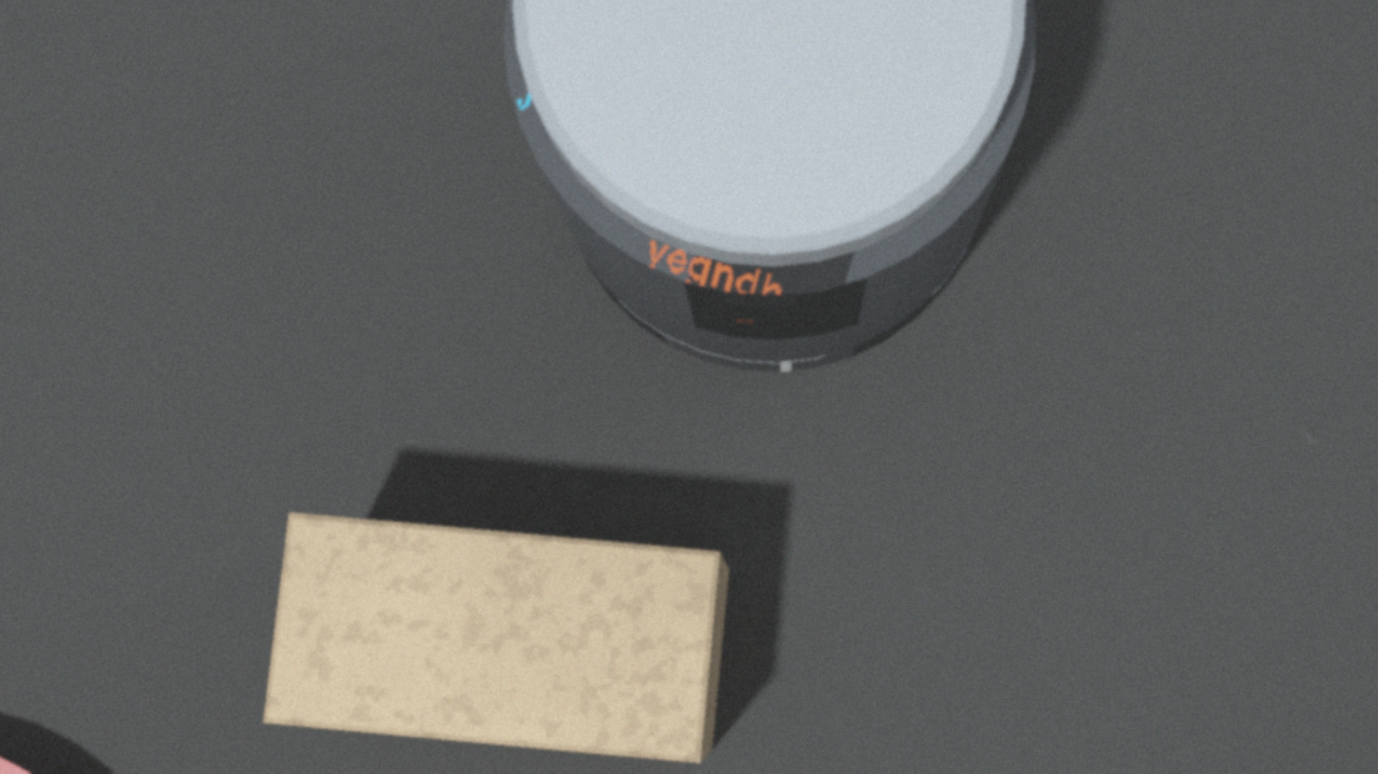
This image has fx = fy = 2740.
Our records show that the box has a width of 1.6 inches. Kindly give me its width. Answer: From what you told me, 1.6 inches.
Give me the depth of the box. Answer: The camera is 21.3 inches from the box.
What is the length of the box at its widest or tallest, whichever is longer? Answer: It's 3.5 inches long.
